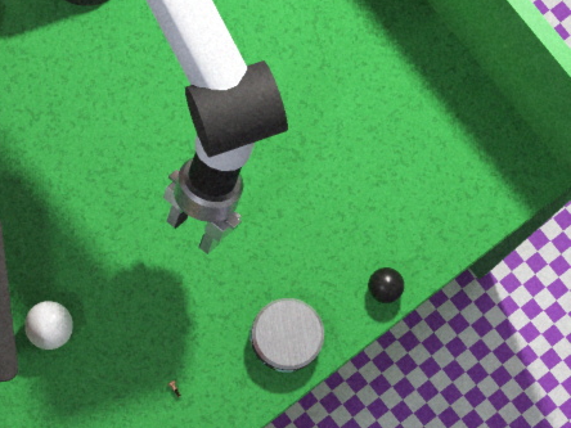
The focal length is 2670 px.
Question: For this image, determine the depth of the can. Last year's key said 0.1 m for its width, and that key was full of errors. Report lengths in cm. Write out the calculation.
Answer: True size ≈ 8.4 cm
Edges: (251, 335), (323, 335)
Size in pixels = 323 - 251 = 72 px
Depth = focal length * true size / size in pixels = 2670 * 8.4 / 72 = 311.5 cm
